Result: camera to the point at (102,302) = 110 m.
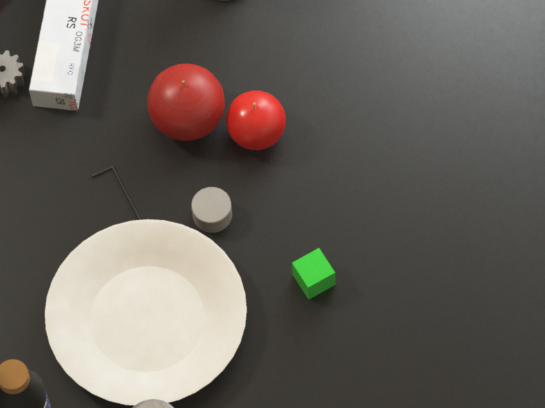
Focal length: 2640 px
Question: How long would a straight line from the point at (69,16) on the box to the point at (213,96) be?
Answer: Approx. 0.19 m

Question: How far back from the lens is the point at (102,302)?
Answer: 110 m can't be right. It looks like about 2.66 m.

